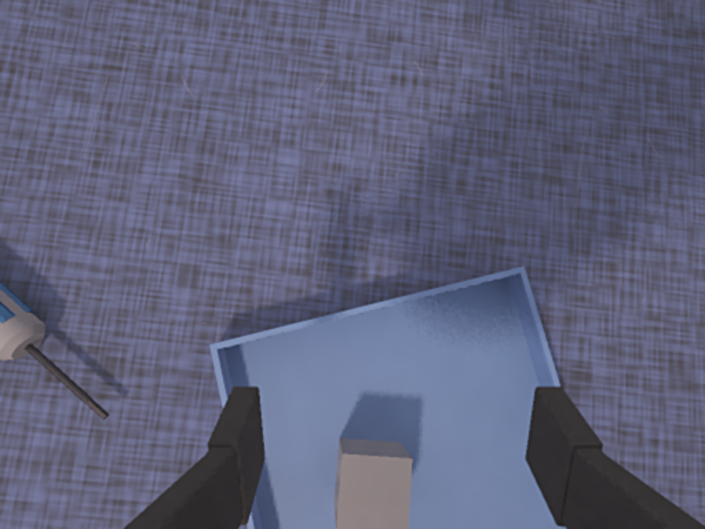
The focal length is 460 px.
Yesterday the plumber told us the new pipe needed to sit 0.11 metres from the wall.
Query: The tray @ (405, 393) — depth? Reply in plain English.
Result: 0.208 metres.
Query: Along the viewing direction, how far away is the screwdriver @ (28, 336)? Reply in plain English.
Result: Close to 0.188 metres.
